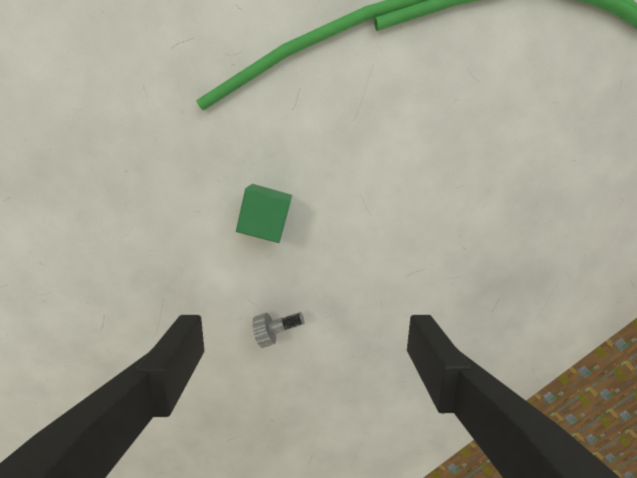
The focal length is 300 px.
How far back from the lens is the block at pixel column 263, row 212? 7.1 inches
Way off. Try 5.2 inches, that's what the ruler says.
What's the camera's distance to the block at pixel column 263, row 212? 5.2 inches
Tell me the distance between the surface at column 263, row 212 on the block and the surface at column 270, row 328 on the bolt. 2.6 inches
